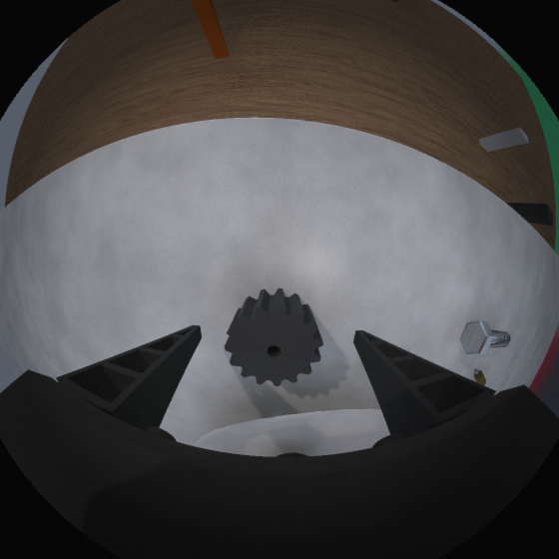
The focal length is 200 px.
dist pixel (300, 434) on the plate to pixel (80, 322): 20 cm
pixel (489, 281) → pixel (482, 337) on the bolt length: 5 cm
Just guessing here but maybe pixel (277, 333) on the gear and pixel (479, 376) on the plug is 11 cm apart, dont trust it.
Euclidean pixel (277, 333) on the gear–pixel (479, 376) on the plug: 23 cm
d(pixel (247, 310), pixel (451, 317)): 14 cm
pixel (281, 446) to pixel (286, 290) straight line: 14 cm
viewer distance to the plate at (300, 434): 12 cm
